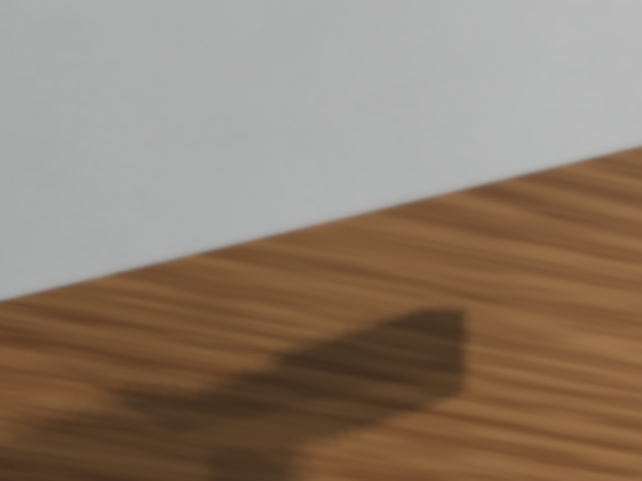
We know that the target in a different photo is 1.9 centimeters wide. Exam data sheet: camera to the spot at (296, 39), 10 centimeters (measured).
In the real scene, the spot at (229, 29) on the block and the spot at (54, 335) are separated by 7.7 centimeters, point to point.
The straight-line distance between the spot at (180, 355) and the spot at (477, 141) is 7.5 centimeters.
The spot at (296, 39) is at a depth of 10 centimeters.
